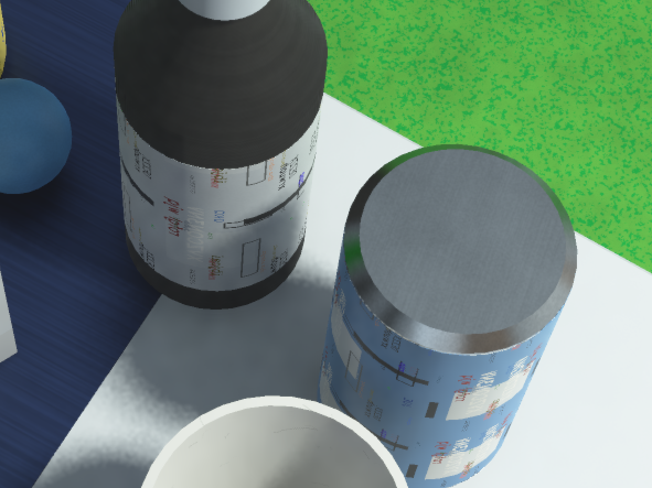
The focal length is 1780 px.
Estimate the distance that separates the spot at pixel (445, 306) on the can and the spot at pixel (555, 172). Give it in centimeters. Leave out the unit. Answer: 107.9
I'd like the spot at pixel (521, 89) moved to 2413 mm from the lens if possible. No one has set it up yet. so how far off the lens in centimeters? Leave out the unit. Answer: 158.3
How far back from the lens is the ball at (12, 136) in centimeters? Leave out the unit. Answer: 59.5
